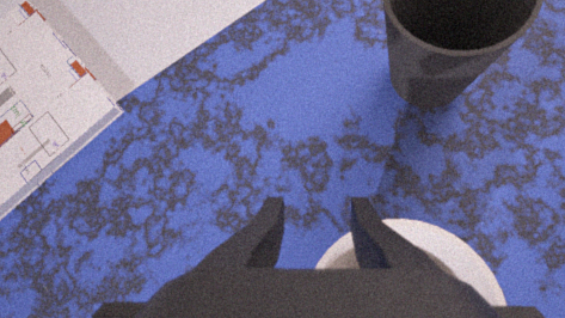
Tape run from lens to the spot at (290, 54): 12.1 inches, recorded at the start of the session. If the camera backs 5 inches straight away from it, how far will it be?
17.1 inches
